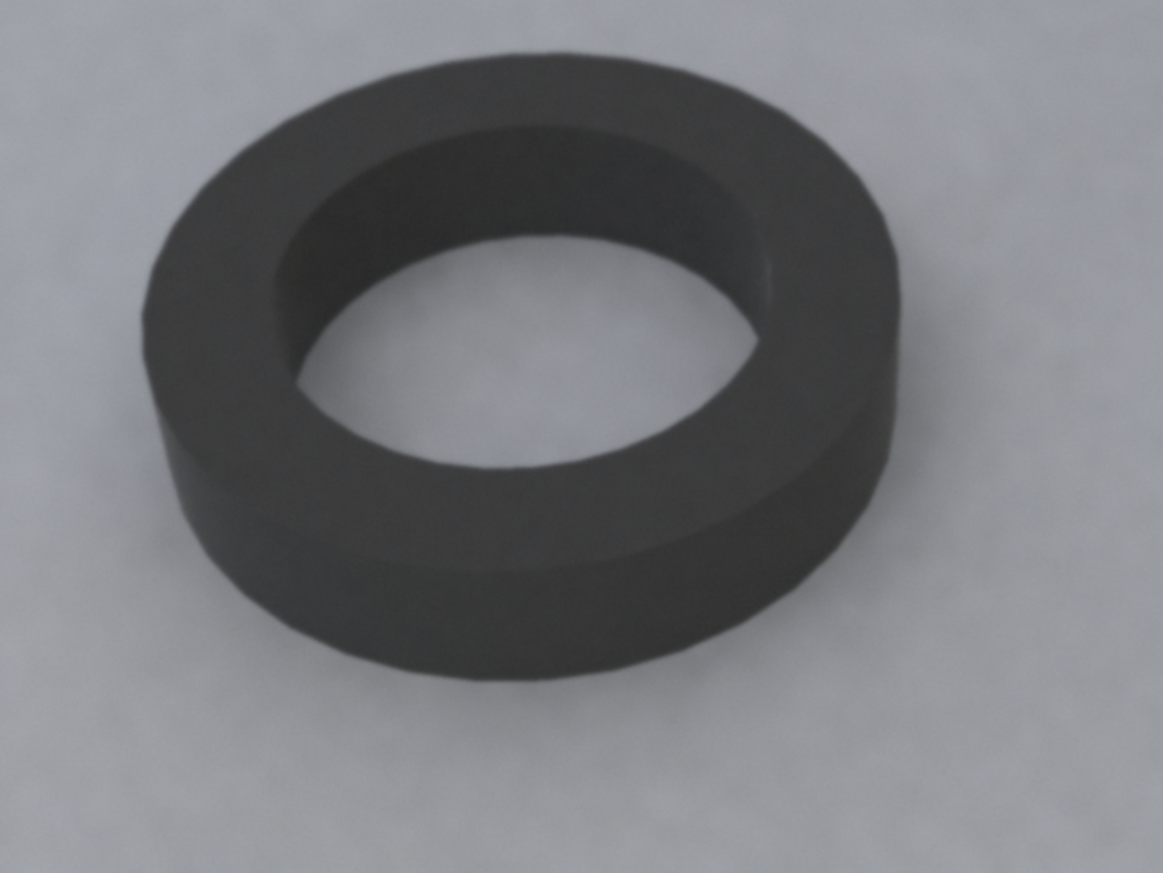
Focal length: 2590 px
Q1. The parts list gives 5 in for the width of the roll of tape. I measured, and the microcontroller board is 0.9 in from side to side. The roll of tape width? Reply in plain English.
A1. 5 in wide.

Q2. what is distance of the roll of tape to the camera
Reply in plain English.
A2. 16 in.

